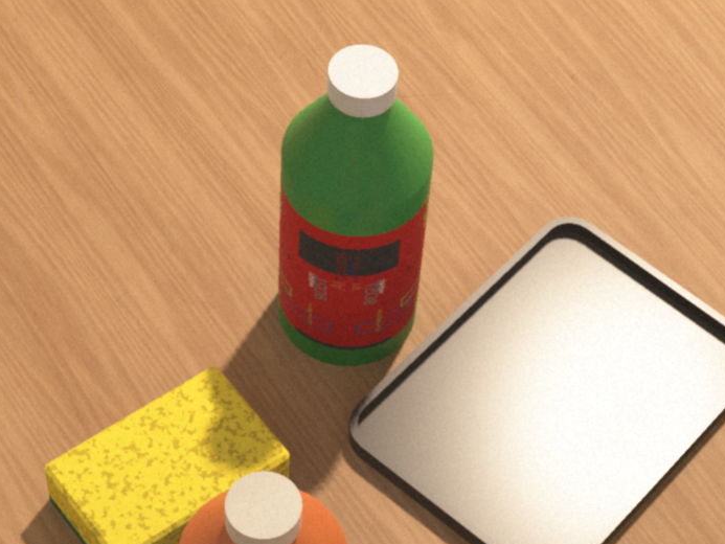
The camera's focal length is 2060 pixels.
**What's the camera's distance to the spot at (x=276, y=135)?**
Estimated at 1.101 m.

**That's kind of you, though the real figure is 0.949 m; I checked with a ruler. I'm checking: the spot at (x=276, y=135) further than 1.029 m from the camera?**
no

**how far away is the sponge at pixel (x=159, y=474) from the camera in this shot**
That's 0.813 m.

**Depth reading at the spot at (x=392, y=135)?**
That's 0.782 m.

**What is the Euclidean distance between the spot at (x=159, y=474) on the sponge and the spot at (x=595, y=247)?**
Straight line: 0.23 m.

